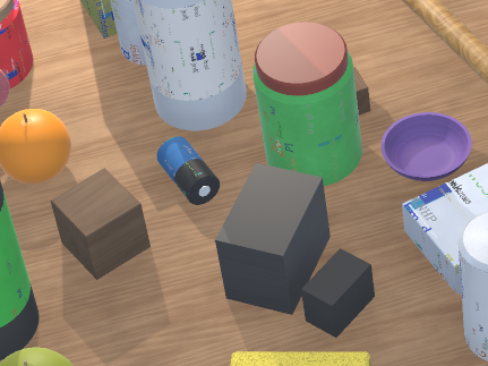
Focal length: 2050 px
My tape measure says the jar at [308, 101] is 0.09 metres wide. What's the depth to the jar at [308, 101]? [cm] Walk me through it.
Real size = 9.0 cm (from the question)
Endpoints: (258, 110), (356, 98)
Size in pixels = √((356 - 258)² + (110 - 98)²) = 99 px
Depth = focal length × real size / size in pixels = 2050 × 9.0 / 99 = 186.4 cm
